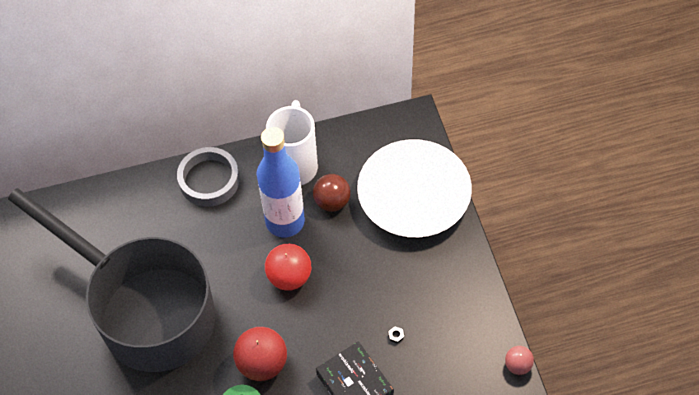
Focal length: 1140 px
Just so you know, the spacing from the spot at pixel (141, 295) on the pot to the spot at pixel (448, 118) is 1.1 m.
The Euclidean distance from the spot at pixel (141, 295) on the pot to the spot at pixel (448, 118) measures 1.1 m.
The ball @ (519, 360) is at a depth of 1.6 m.
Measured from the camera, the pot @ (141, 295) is 1.7 m away.
